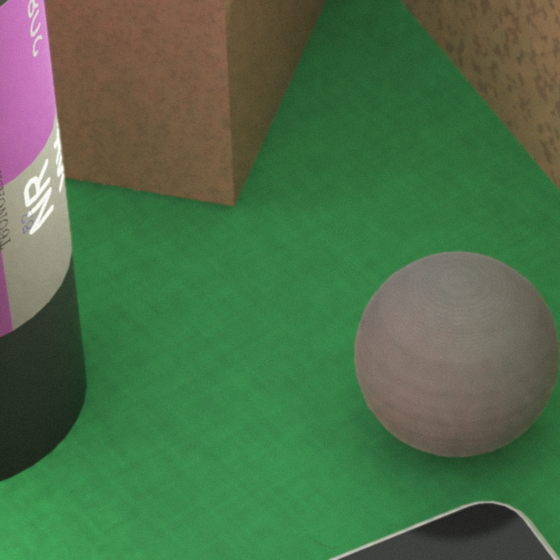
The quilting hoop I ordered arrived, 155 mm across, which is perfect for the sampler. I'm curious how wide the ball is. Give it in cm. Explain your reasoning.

Depth ≈ 47.9 cm
Endpoints: (364, 311), (549, 397)
Apparent span = √((549 − 364)² + (397 − 311)²) = 204 px
Focal length ≈ 2330 px
True span = depth × apparent span ÷ focal length = 47.9 × 204 ÷ 2330 = 4.2 cm
